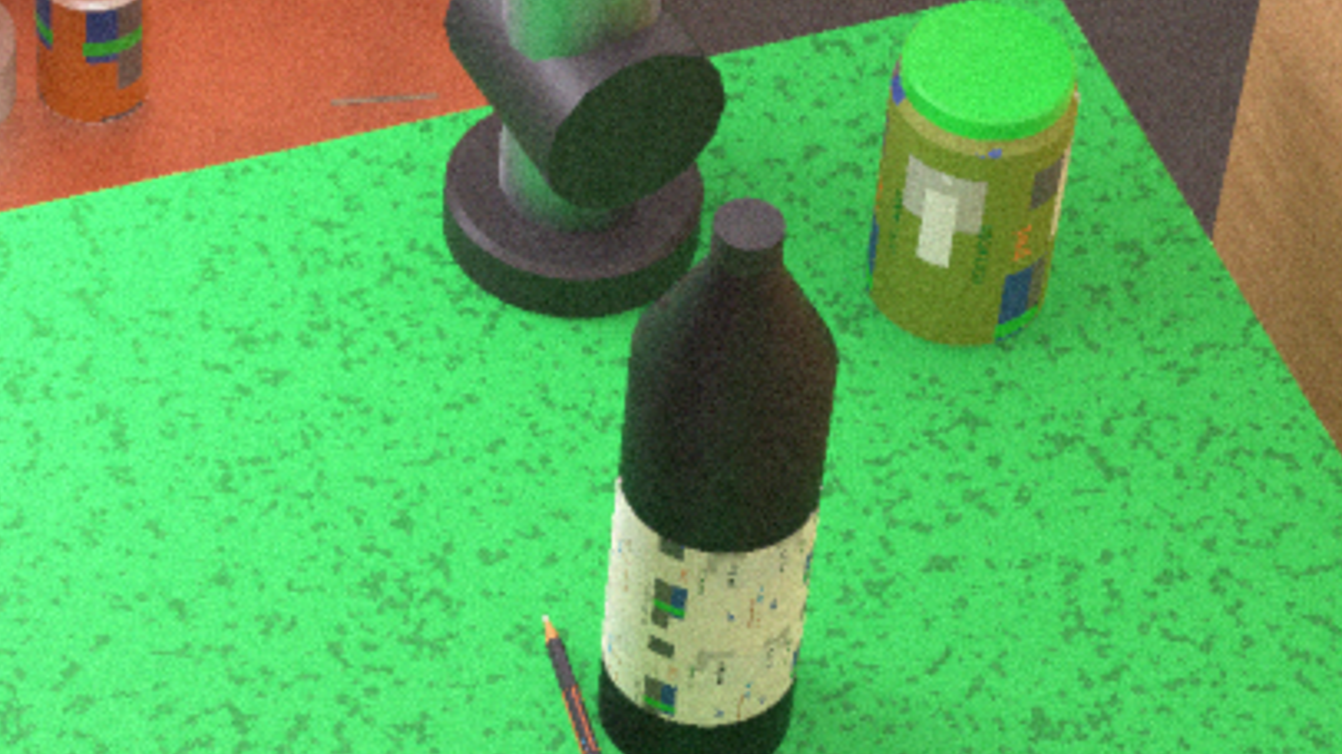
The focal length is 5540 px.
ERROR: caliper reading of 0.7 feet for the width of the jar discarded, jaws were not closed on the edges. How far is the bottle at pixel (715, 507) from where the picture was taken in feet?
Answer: around 7.7 feet
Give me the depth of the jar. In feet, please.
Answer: around 8.4 feet
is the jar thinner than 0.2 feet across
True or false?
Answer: false
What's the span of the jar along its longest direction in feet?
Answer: around 0.5 feet
